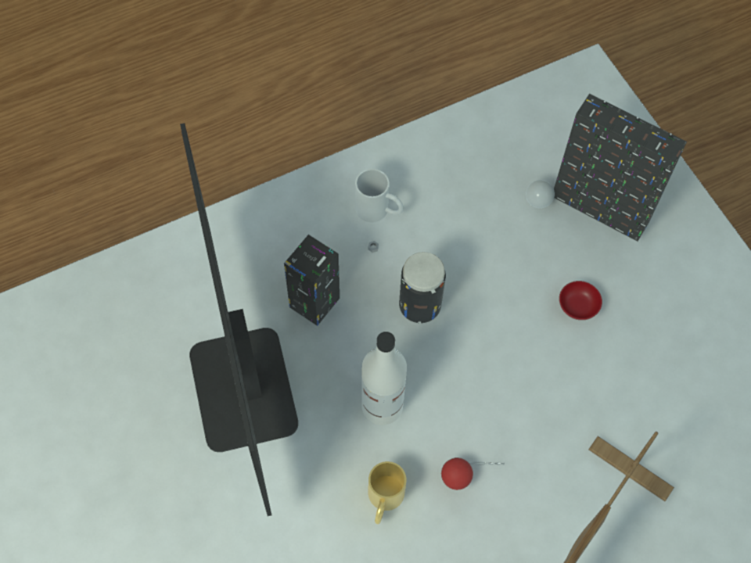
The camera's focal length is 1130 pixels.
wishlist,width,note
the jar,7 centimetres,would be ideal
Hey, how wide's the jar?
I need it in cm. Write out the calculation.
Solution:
Distance from the camera ≈ 204.5 cm
Edges: (401, 285), (443, 289)
Span in the image = sqrt((443 - 401)^2 + (289 - 285)^2) = 42 px
Actual span = distance from the camera * span in the image / focal length = 204.5 * 42 / 1130 = 7.6 cm
